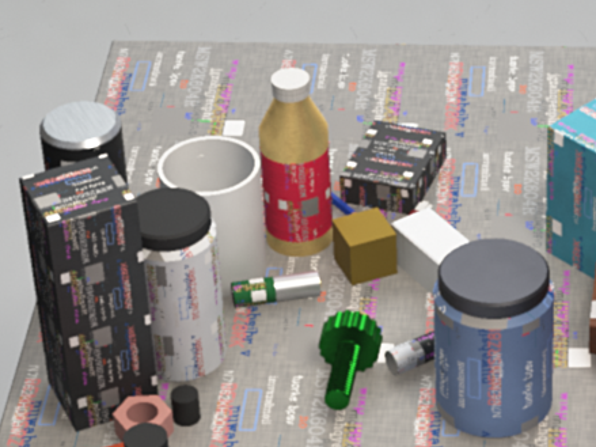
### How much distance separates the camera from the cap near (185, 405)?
Maybe 185 cm.

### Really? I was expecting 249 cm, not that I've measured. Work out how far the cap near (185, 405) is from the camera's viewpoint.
I'd estimate 185 cm.

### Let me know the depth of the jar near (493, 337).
Roughly 177 cm.

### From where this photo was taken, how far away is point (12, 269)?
Point (12, 269) sits about 353 cm away.

